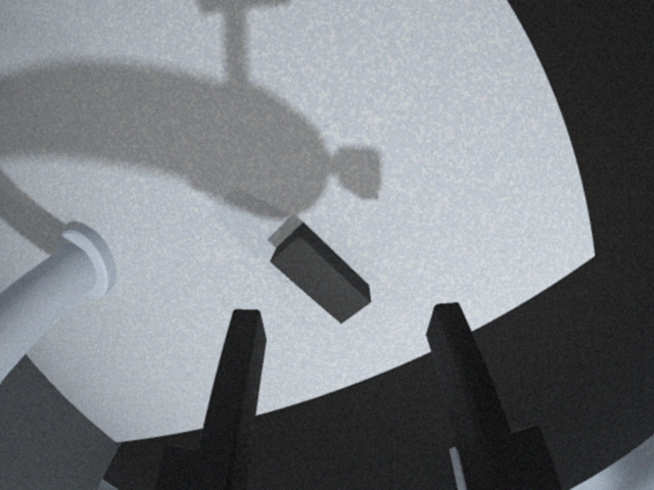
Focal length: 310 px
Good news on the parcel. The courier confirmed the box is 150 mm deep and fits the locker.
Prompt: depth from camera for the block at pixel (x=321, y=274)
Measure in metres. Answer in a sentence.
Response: The camera is 0.252 m from the block at pixel (x=321, y=274).

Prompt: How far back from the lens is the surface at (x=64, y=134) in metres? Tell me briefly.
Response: About 0.237 m from the camera.

